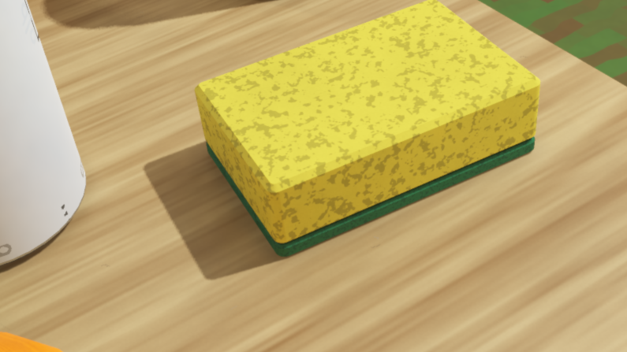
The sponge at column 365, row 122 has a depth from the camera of 12.2in.
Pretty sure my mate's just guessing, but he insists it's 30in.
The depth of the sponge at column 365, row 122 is 12.2in.
